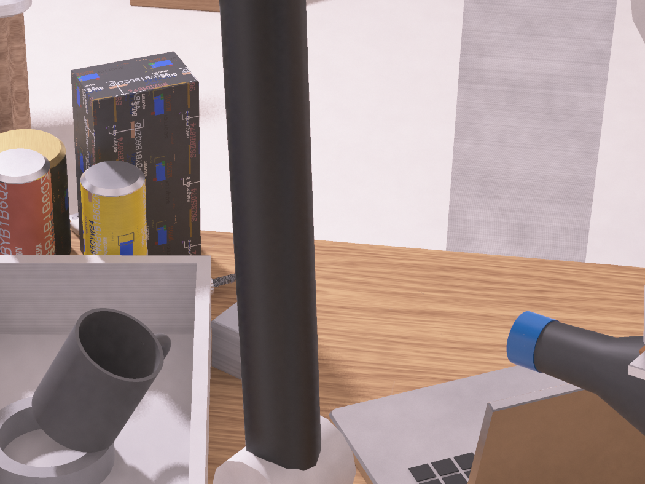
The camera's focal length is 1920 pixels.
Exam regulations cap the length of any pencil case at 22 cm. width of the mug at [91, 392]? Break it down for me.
Distance from the camera ≈ 140.9 cm
Edges: (56, 355), (138, 404)
Apparent size = √((138 − 56)² + (404 − 355)²) = 96 px
Real size = distance from the camera × apparent size ÷ focal length = 140.9 × 96 ÷ 1920 = 7.0 cm
